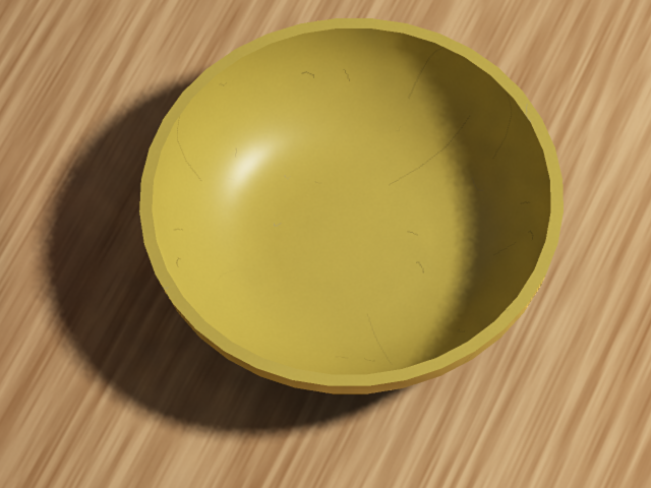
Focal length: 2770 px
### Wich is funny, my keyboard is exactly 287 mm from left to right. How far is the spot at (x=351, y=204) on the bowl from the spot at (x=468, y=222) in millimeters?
About 30 mm, straight-line.

